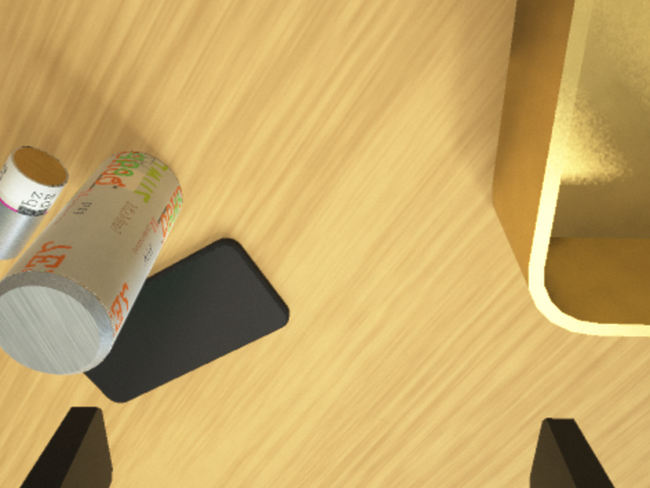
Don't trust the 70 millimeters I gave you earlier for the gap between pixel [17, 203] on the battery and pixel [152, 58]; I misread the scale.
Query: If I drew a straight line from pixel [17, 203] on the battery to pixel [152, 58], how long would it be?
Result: I get 108 millimeters.
